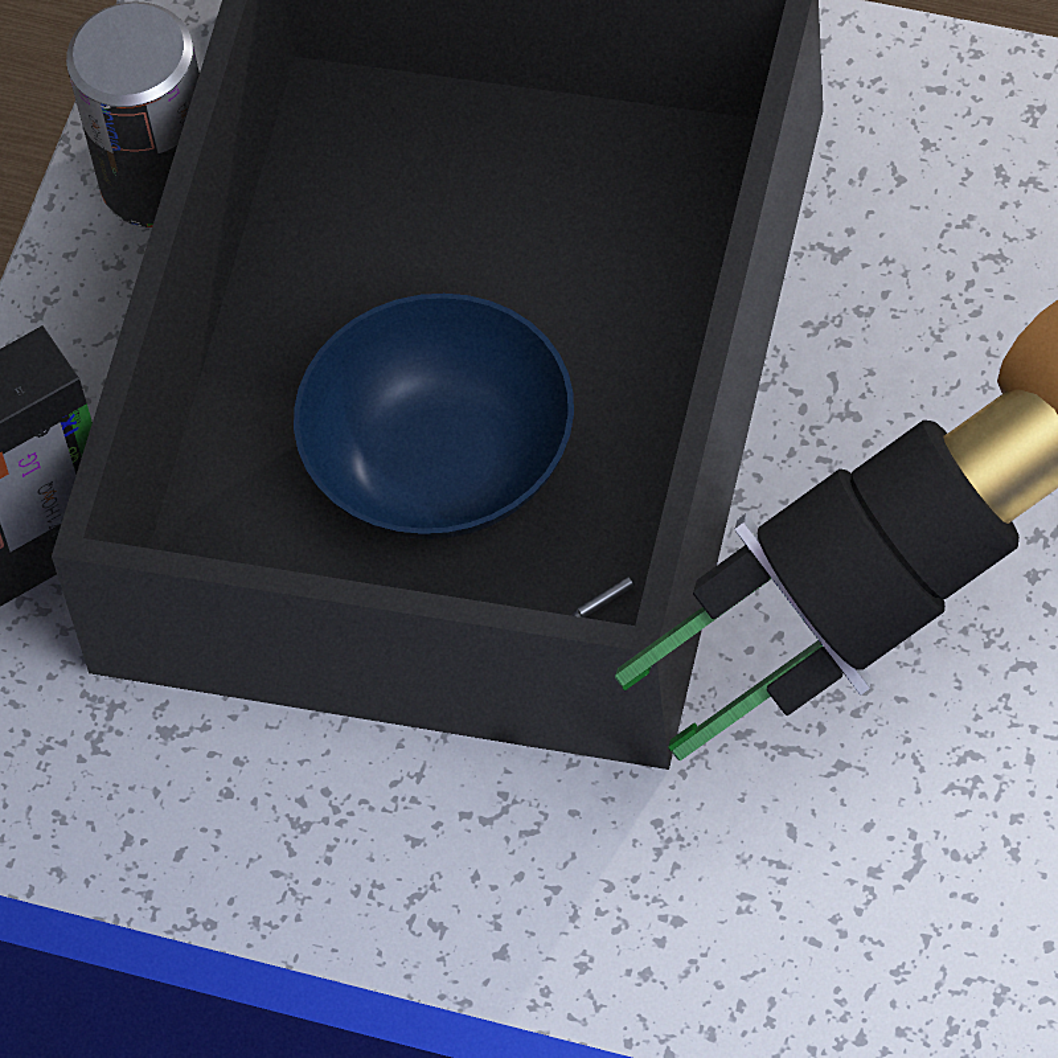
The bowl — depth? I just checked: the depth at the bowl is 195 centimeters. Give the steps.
Distance from the camera = 195.0 cm, as given
No estimate is needed, so the answer is 195.0 cm.
